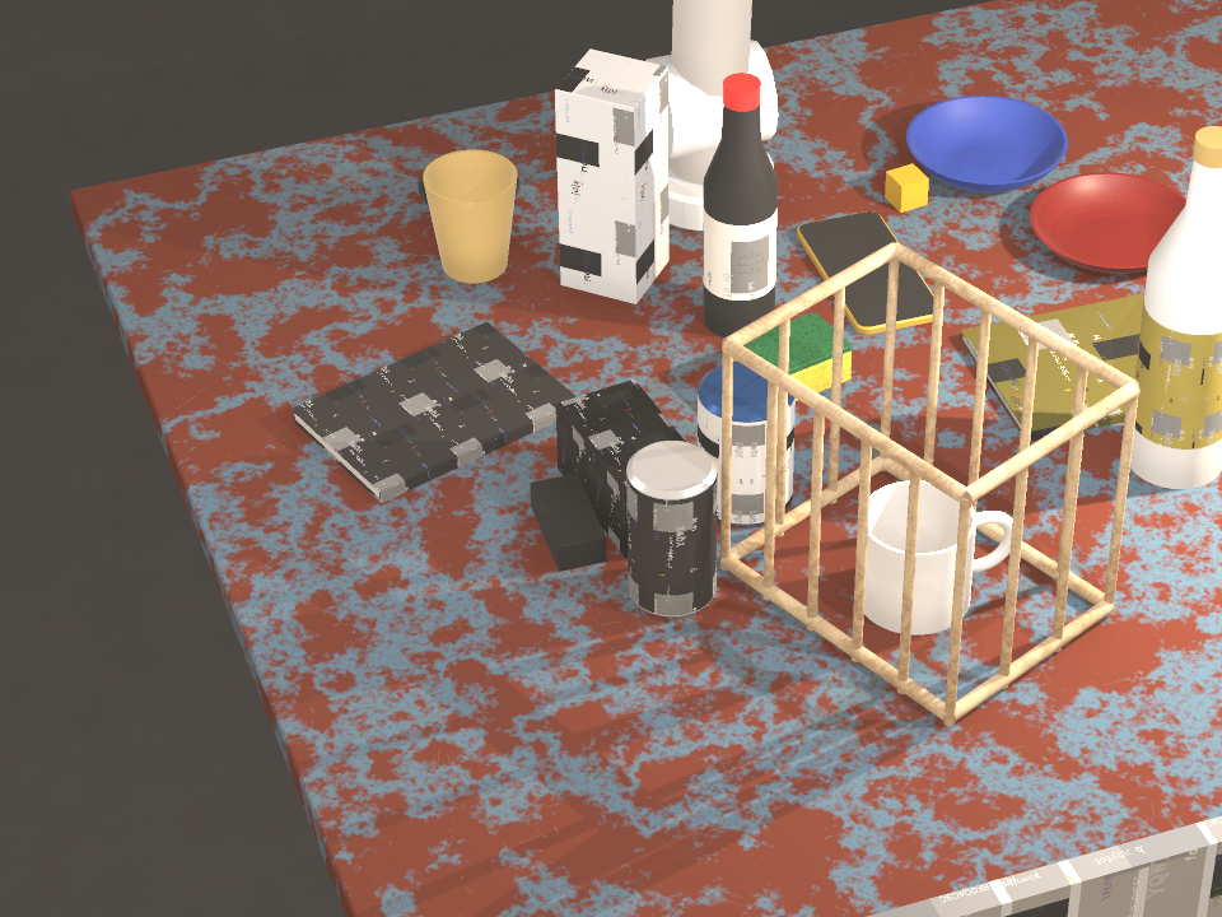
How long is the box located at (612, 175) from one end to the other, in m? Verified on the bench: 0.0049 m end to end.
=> It looks closer to 0.21 m, so I'd double-check that 0.0049 m.
